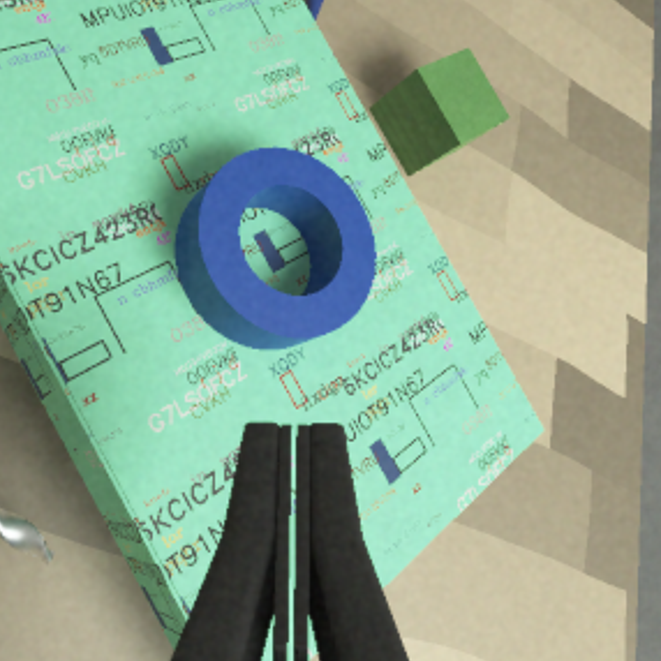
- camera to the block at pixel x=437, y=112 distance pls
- The camera depth at the block at pixel x=437, y=112 is 25.6 centimetres.
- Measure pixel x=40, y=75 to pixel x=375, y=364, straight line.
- The vector from pixel x=40, y=75 to pixel x=375, y=364 has a length of 12.8 centimetres.
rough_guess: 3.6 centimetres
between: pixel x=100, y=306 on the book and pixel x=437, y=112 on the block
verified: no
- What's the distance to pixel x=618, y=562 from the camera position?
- Along the camera's viewing axis, pixel x=618, y=562 is 30 centimetres out.
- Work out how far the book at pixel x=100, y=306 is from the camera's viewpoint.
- In camera coordinates, the book at pixel x=100, y=306 has a depth of 17.7 centimetres.
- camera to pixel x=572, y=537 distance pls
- The distance from the camera to pixel x=572, y=537 is 29 centimetres.
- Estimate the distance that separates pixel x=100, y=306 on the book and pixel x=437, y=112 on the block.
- Taking depth into account, pixel x=100, y=306 on the book and pixel x=437, y=112 on the block are 14.9 centimetres apart.
